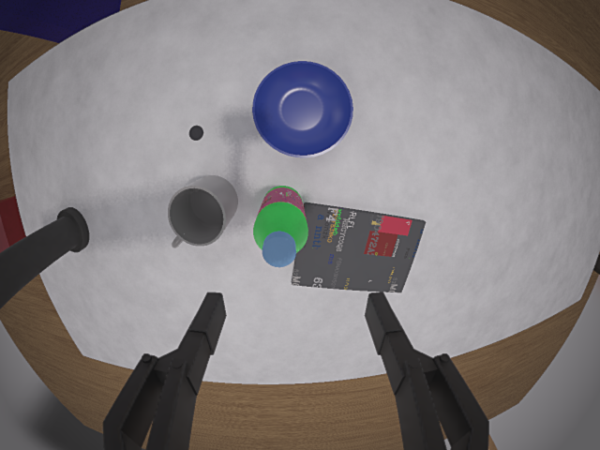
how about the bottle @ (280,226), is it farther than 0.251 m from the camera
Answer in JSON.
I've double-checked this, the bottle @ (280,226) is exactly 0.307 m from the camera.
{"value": true}
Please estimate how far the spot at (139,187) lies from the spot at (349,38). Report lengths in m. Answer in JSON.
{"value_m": 0.513}
